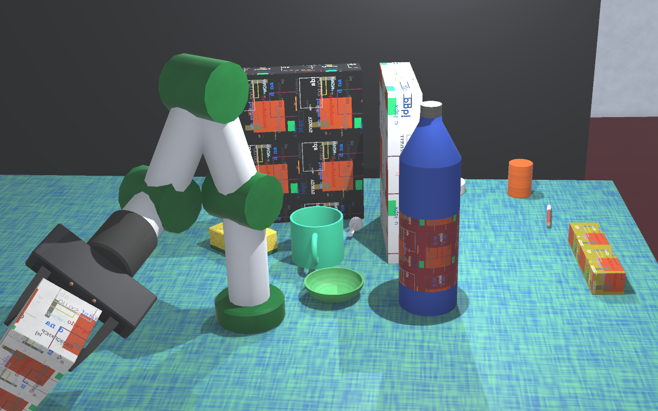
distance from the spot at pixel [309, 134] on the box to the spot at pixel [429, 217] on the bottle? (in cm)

39.9 centimetres

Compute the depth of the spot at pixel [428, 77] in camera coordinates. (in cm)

206.9 centimetres

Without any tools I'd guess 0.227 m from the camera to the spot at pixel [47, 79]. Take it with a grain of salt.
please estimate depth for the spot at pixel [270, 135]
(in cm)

155.5 centimetres

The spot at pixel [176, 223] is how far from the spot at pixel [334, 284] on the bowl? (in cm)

30.4 centimetres

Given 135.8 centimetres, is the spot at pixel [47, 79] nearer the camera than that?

no

